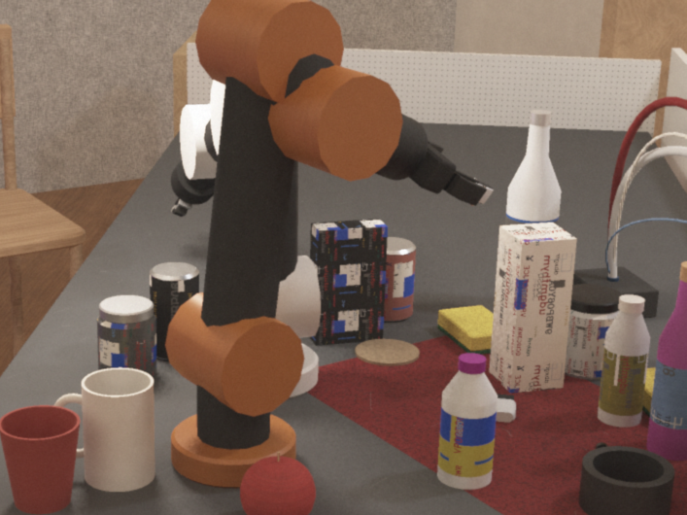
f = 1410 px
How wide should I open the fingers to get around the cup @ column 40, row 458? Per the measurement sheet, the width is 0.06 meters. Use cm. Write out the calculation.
Physical span = 6.0 cm, as given
No estimate is needed, so the answer is 6.0 cm.
